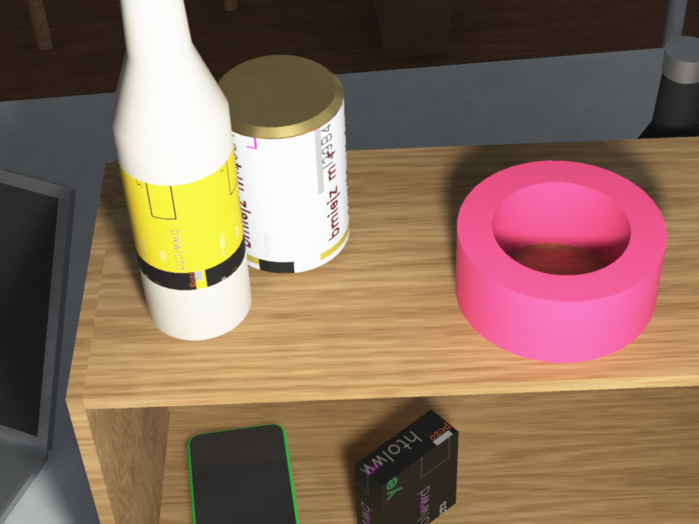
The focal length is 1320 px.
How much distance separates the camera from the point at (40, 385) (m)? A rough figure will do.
1
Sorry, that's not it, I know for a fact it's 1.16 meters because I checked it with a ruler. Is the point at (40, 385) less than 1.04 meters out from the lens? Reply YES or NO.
NO
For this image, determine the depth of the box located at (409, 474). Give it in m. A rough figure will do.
1.04
